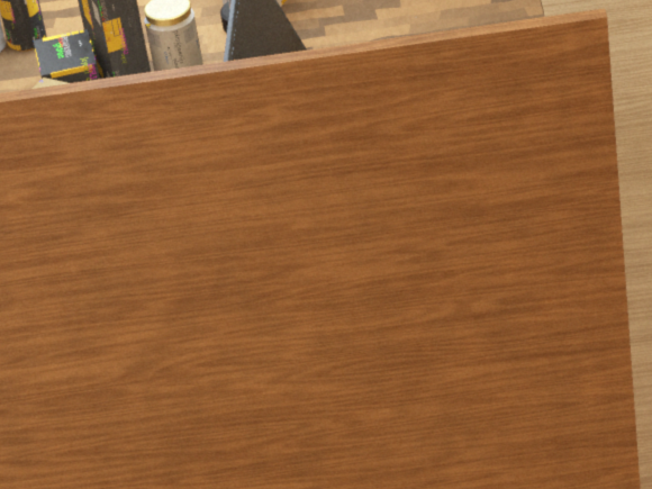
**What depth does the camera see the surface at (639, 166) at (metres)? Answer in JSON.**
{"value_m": 4.79}

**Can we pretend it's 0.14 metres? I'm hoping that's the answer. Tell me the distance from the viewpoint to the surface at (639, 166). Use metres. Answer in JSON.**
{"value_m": 4.79}

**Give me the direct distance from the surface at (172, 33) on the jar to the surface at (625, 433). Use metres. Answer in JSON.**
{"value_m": 0.95}

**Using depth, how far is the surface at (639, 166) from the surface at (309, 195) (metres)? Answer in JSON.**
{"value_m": 1.69}

